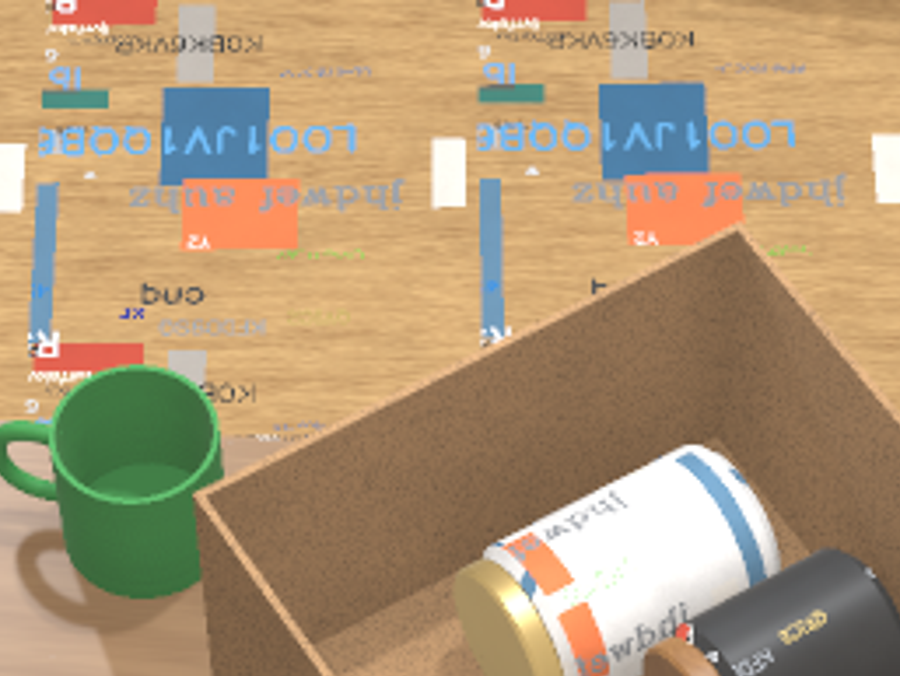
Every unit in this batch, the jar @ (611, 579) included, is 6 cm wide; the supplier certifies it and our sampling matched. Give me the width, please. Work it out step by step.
True size ≈ 6.0 cm (from the question)
So the width is 6.0 cm.
